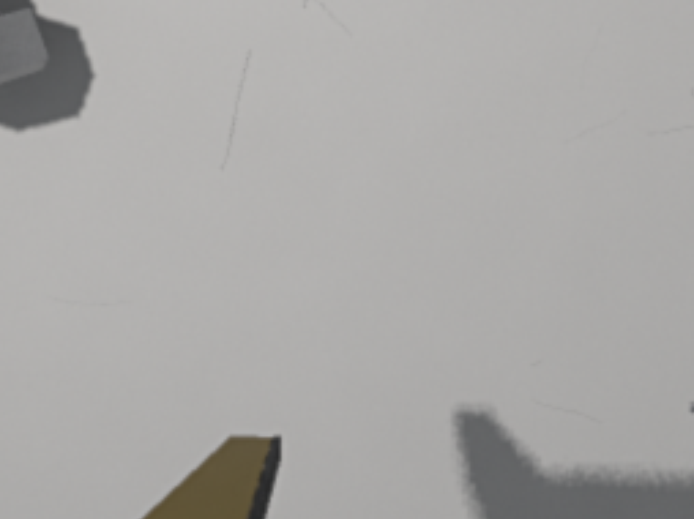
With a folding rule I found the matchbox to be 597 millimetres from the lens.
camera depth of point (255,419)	262 millimetres.
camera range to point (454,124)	225 millimetres.
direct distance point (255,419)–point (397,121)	96 millimetres.
